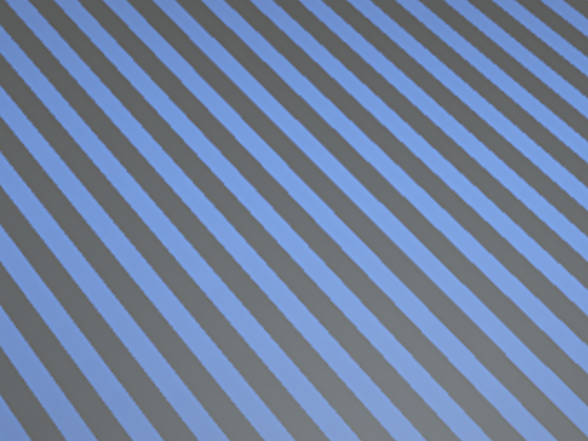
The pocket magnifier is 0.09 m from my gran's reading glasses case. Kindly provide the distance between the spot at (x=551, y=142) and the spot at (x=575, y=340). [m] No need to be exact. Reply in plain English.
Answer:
Measured in 3D, the distance from the spot at (x=551, y=142) to the spot at (x=575, y=340) is 0.3 m.
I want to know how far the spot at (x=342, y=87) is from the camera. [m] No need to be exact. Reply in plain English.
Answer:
The range from the camera to the spot at (x=342, y=87) is 2.1 m.
